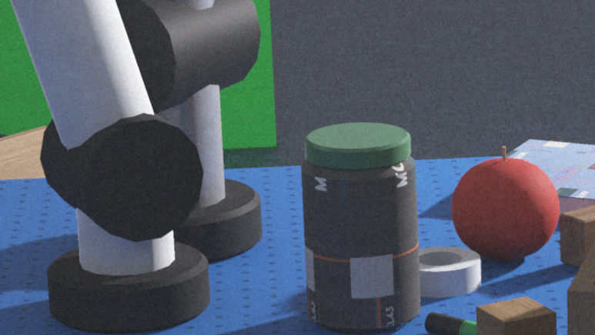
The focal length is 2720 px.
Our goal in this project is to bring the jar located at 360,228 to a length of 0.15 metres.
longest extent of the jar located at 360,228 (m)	0.14
